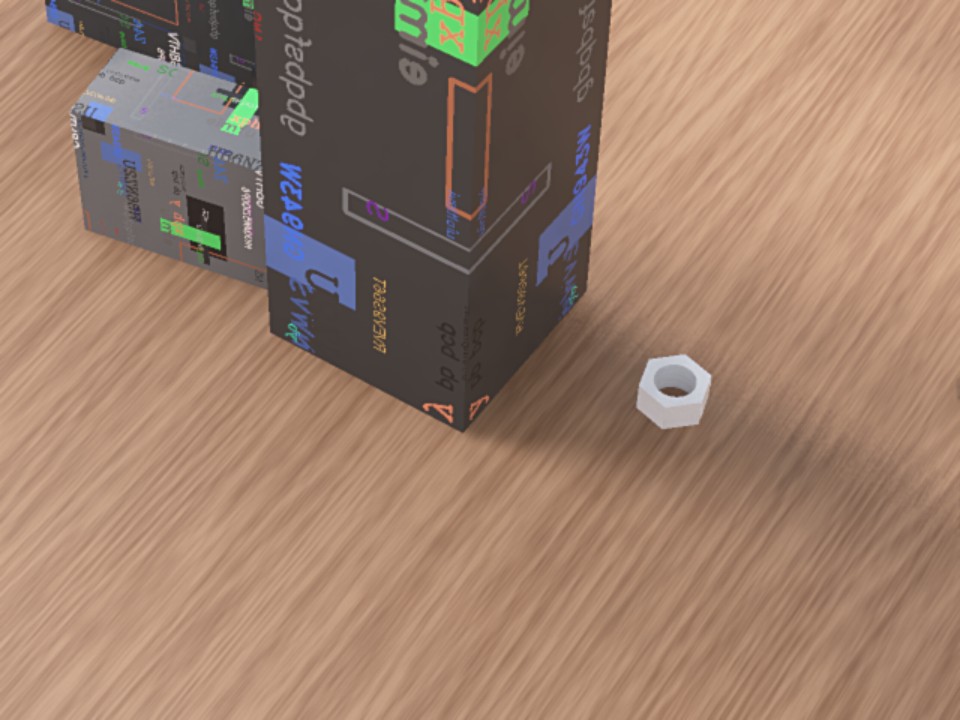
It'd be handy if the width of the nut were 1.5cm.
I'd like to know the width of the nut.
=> 2.1cm
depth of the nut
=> 75.1cm
